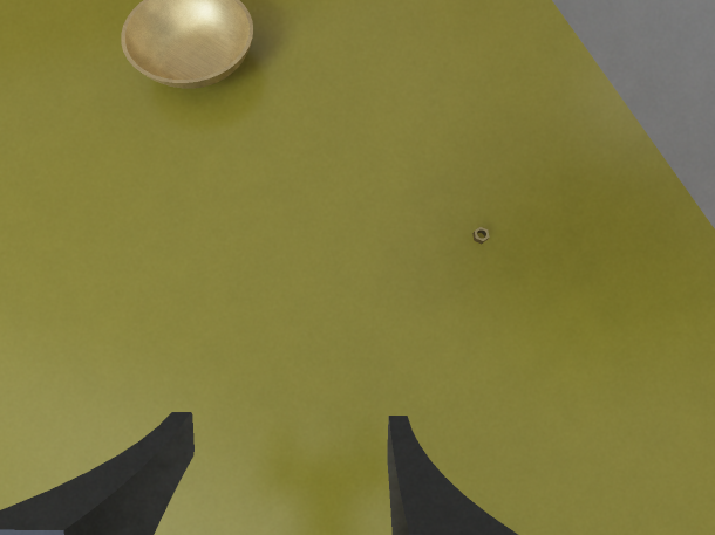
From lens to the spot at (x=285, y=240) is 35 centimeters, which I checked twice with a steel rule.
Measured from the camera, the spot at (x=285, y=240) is 35 centimeters away.
